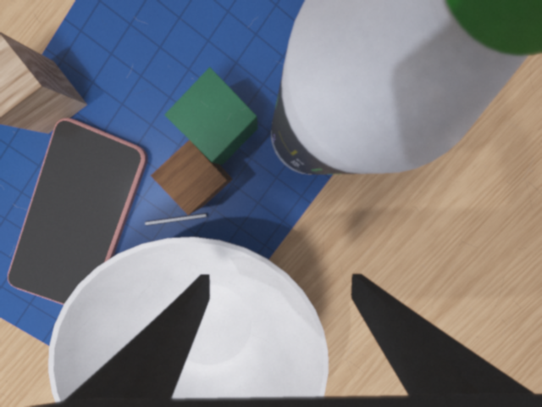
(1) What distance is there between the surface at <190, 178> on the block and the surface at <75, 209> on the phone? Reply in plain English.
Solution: The 3D distance between the surface at <190, 178> on the block and the surface at <75, 209> on the phone comes to 103 mm.
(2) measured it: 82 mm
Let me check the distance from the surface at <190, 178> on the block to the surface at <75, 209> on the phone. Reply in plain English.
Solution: The surface at <190, 178> on the block and the surface at <75, 209> on the phone are 82 mm apart.
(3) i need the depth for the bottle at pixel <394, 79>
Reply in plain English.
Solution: Seen from the camera, the bottle at pixel <394, 79> lies at a depth of 40 mm.
